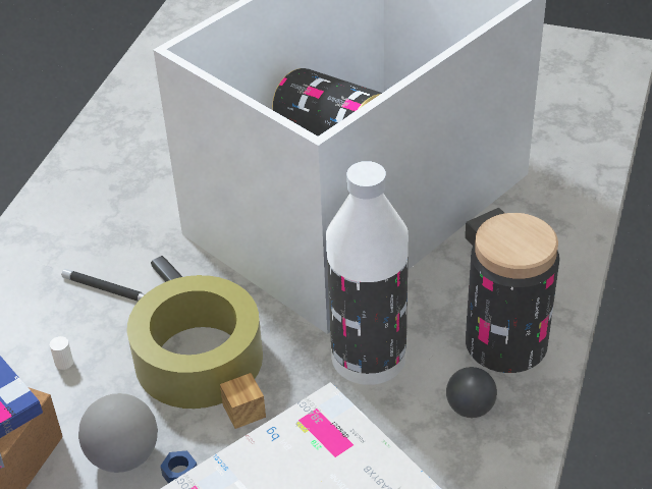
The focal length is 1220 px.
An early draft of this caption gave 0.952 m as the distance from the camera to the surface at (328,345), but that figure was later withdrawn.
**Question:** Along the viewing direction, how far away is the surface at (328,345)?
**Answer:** approx. 1.098 m

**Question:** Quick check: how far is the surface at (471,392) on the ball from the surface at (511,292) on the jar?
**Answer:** approx. 0.09 m

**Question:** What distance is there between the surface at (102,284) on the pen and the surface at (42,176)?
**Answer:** approx. 0.192 m

